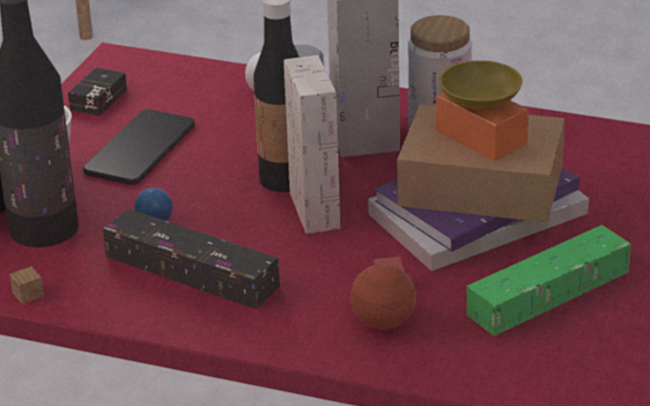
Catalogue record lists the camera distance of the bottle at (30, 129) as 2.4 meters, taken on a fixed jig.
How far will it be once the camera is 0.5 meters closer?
1.9 meters
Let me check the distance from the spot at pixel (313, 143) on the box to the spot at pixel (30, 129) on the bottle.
0.4 meters
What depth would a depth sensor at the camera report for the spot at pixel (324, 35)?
4.8 meters
